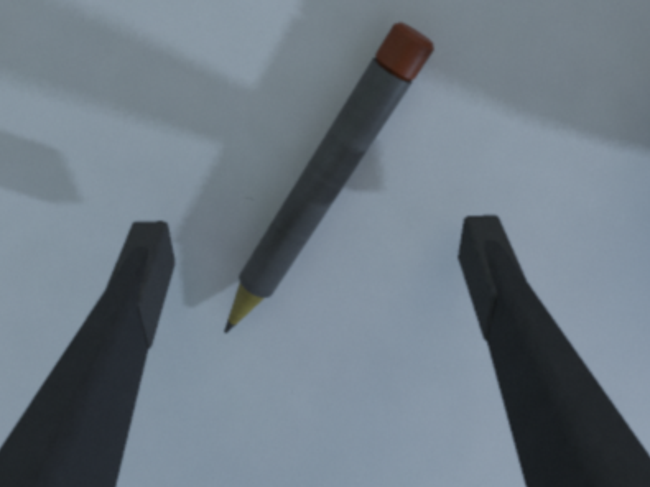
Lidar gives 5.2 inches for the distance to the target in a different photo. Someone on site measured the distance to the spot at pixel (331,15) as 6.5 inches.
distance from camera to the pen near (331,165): 7 inches
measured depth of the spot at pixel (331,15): 6.5 inches
